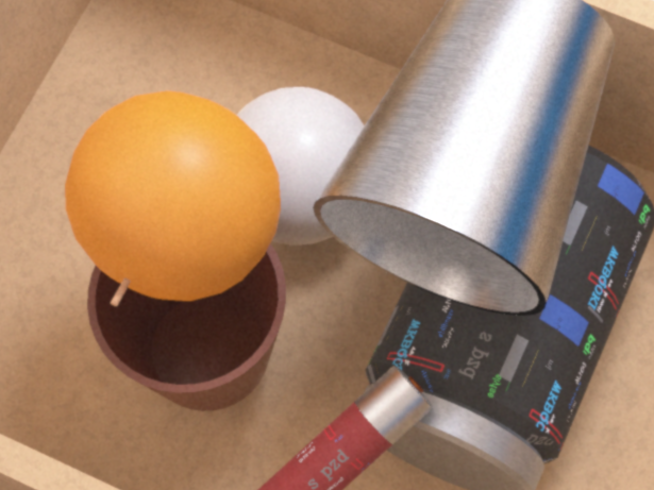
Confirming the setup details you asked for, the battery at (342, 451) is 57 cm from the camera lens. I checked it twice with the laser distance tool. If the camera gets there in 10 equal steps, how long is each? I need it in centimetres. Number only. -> 5.7
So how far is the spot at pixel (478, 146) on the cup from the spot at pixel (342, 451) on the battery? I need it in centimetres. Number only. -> 13.2
